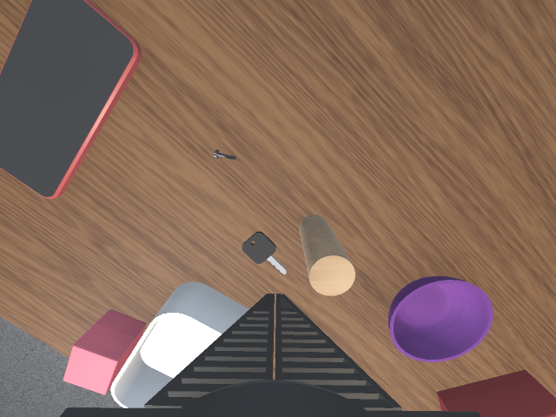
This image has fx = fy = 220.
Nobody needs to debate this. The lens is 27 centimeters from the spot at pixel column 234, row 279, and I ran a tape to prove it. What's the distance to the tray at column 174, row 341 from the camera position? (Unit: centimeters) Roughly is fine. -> 29 centimeters
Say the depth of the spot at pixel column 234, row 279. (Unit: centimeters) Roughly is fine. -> 27 centimeters
